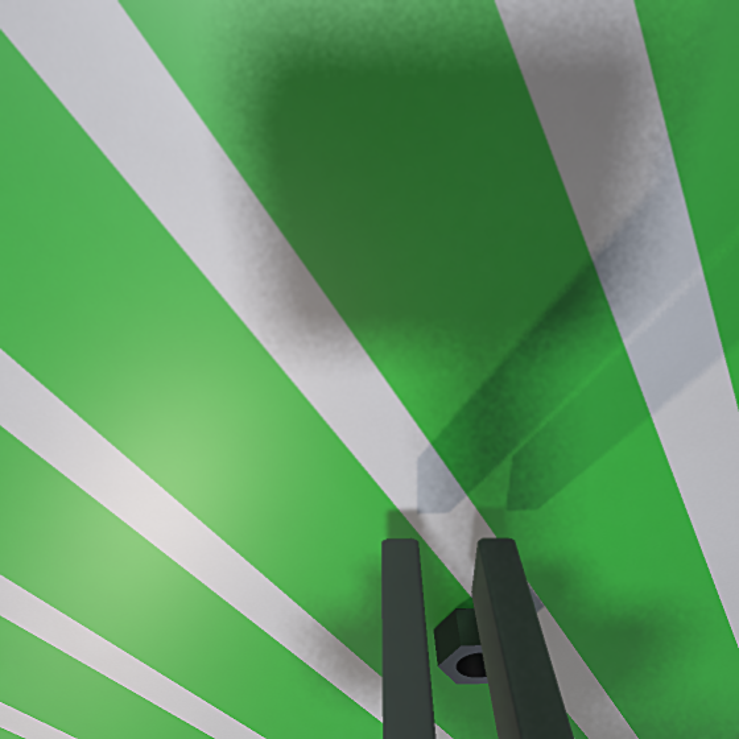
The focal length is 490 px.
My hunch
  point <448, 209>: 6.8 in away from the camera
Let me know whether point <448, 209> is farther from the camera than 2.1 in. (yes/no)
Yes.
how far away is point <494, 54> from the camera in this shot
2.6 in.
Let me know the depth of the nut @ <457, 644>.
5 in.
